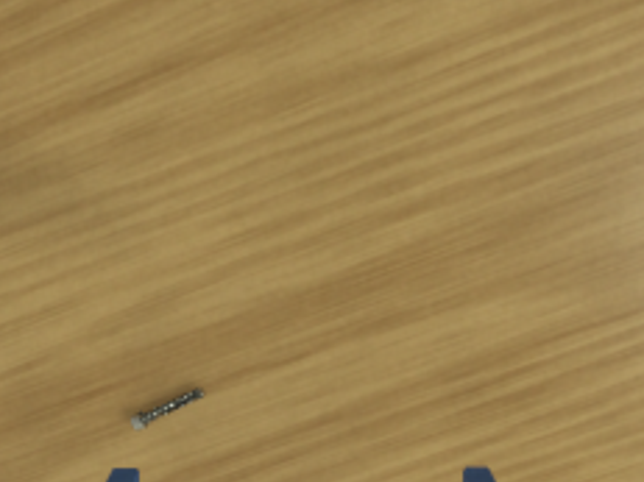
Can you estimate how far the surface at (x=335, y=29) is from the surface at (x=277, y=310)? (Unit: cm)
9.5 centimetres

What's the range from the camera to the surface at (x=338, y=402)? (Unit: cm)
26.5 centimetres

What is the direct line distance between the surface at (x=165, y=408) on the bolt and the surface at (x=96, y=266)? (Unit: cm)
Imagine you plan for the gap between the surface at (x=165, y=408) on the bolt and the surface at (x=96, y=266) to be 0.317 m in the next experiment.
5.6 centimetres

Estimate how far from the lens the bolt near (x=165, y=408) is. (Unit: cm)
26.2 centimetres

